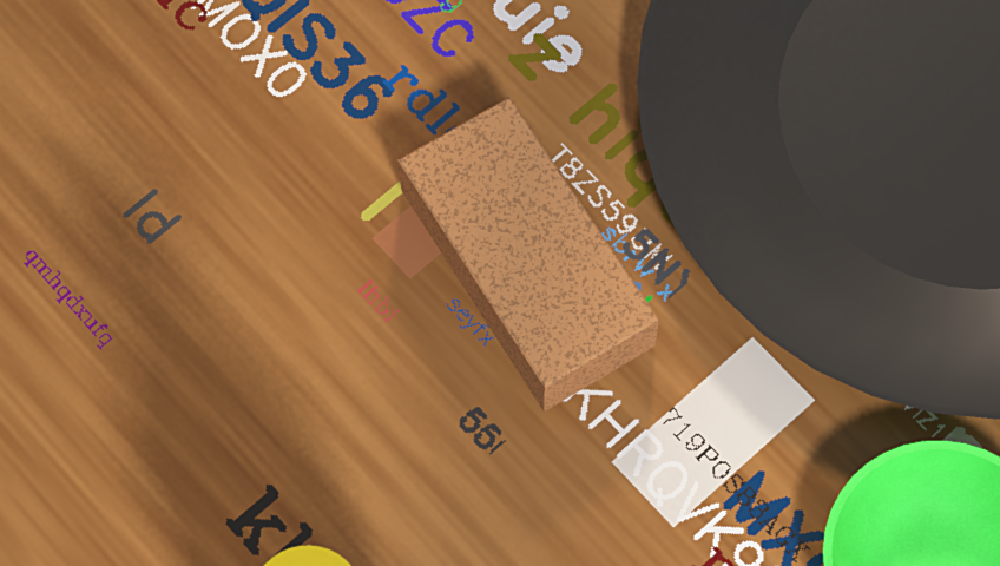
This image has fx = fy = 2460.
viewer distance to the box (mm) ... 887
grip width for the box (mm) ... 53
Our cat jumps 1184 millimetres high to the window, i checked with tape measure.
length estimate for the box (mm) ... 106
